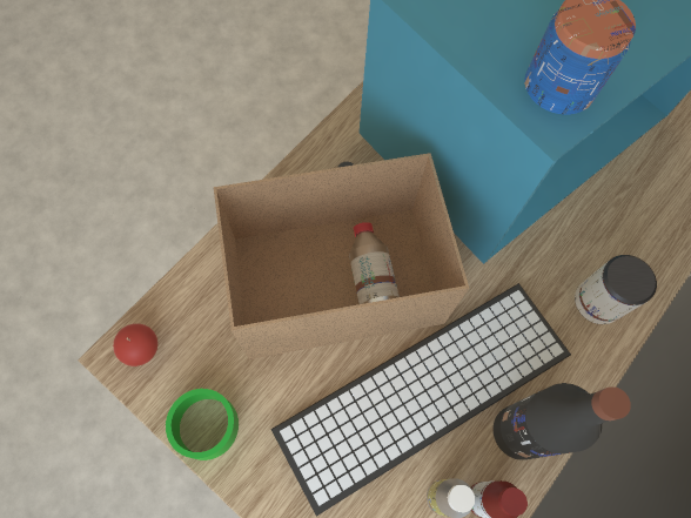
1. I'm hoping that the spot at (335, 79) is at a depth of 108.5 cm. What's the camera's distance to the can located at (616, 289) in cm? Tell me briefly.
81 cm or so.
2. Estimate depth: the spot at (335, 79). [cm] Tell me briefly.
Looks like 199.8 cm.
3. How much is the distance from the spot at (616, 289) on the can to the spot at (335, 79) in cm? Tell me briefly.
Just about 141.6 cm.
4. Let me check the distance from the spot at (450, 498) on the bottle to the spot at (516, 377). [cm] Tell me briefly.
About 23.2 cm.
